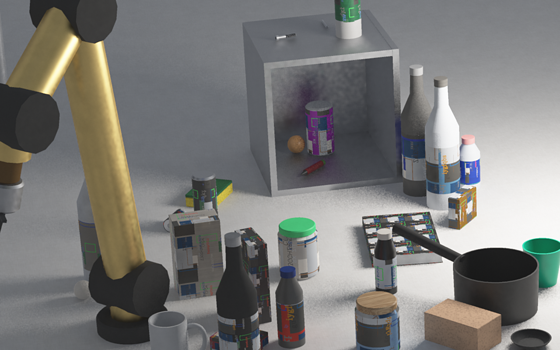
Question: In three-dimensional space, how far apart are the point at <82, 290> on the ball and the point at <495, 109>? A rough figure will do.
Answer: Approx. 1.4 meters.

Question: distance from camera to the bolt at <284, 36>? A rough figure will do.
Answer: Approx. 4.5 meters.

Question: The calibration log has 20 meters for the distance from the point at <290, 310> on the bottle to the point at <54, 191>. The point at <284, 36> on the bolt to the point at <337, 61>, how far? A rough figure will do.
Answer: Approx. 0.2 meters.

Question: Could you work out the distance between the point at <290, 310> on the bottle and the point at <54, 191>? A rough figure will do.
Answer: Roughly 1 meter. The 20 meters figure must have the wrong number or unit.

